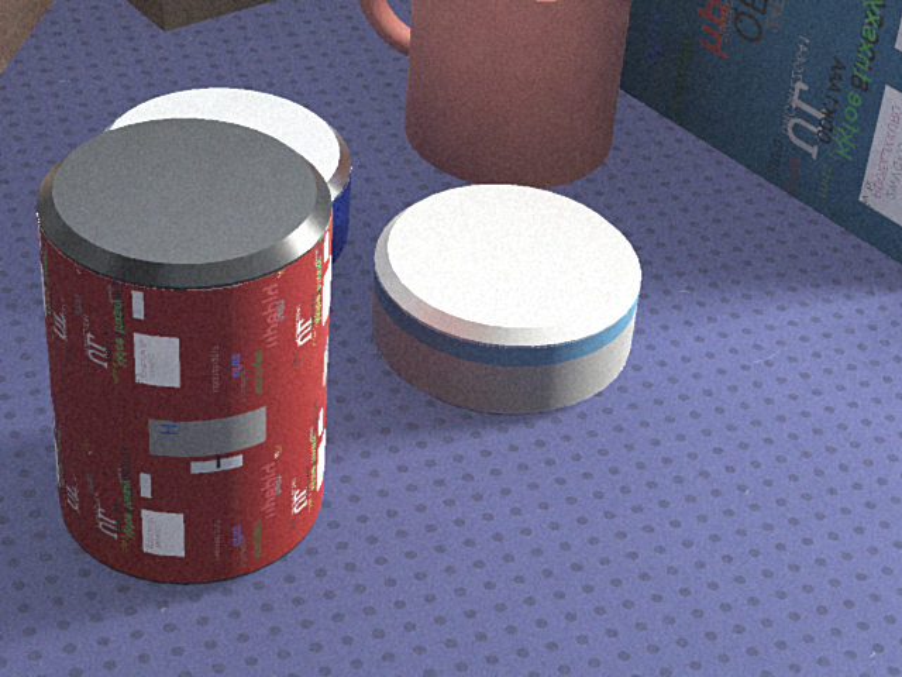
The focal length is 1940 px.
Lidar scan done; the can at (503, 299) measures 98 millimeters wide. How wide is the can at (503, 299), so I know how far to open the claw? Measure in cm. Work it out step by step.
True size = 9.8 cm (your figure)
Answer: 9.8 cm
